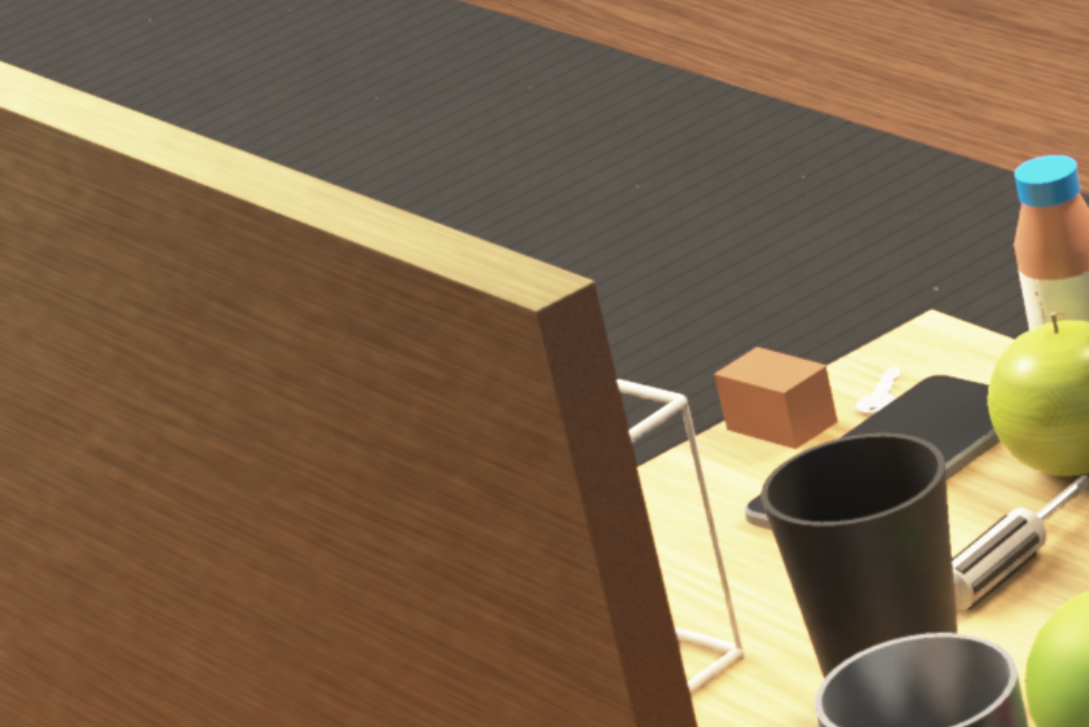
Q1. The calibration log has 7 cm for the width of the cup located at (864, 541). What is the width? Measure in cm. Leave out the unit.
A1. 7

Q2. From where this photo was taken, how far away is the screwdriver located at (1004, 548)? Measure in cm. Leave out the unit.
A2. 204

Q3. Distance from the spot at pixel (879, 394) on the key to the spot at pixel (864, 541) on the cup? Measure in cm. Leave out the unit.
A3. 34

